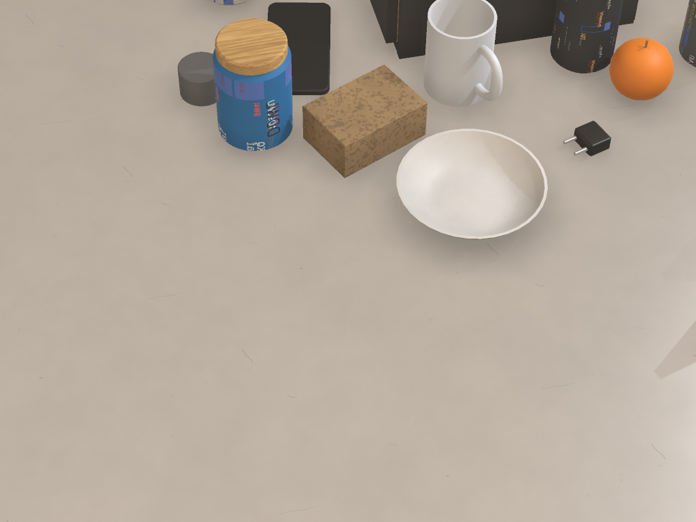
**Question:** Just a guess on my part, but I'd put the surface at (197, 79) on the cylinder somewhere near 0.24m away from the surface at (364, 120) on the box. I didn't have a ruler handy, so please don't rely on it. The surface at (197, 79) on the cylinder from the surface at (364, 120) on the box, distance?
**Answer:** Somewhere around 0.19m.

